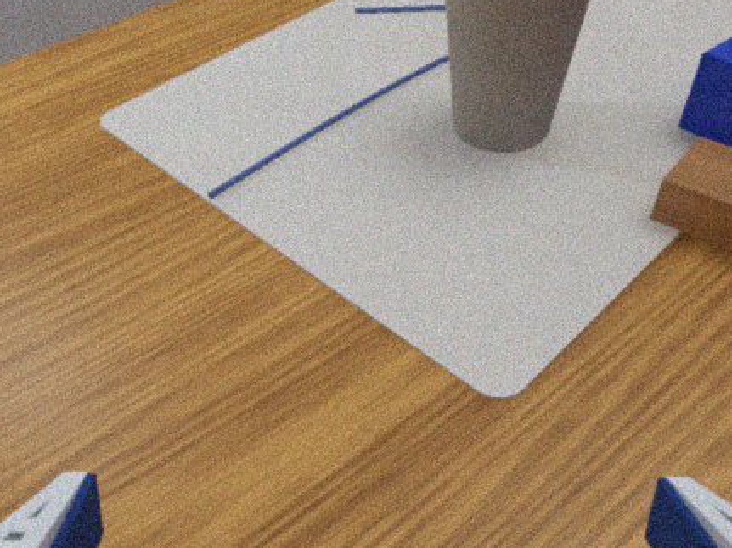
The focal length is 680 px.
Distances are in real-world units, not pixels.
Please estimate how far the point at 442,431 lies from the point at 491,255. ~3.8 inches
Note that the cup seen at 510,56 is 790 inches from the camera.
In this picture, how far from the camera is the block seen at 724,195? ~12.1 inches
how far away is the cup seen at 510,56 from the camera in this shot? 790 inches can't be right. It looks like about 13 inches.
